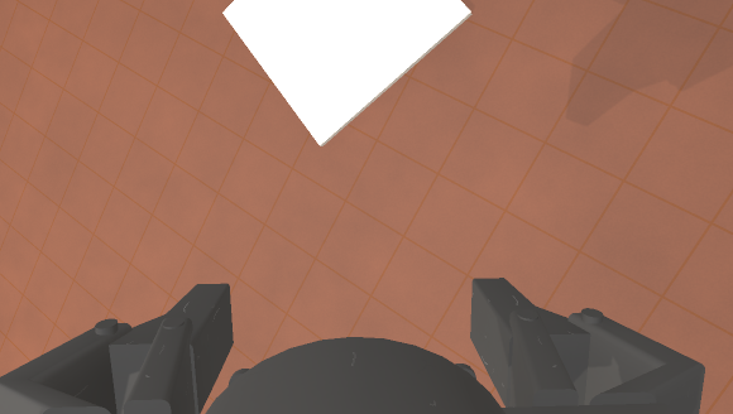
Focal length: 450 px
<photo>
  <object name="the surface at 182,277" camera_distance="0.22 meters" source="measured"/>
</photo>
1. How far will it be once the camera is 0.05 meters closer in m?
0.17 meters
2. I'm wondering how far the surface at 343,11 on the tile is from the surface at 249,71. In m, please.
0.05 meters
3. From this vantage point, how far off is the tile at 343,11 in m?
0.18 meters
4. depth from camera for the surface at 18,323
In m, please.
0.26 meters
